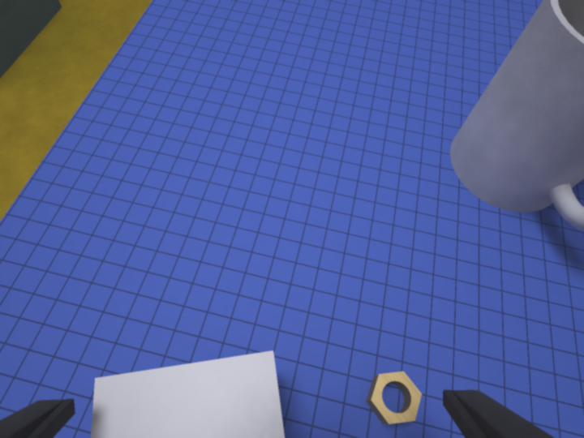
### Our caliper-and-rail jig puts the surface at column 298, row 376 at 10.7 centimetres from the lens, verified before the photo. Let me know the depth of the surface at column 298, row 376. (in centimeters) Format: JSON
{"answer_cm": 10.7}

